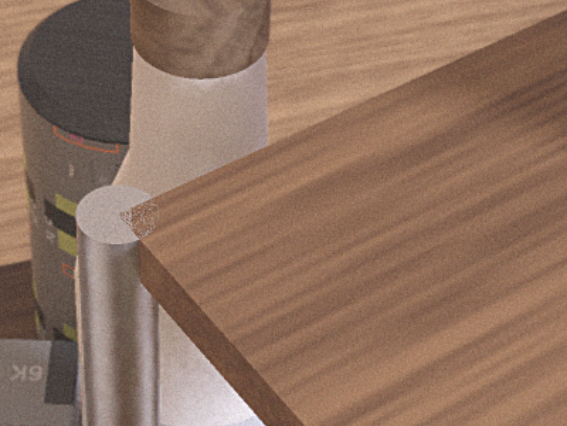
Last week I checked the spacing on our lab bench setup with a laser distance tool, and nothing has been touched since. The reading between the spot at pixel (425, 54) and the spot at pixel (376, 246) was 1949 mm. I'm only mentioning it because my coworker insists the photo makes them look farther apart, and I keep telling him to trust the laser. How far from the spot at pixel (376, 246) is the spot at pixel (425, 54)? The spot at pixel (425, 54) and the spot at pixel (376, 246) are 1949 mm apart.
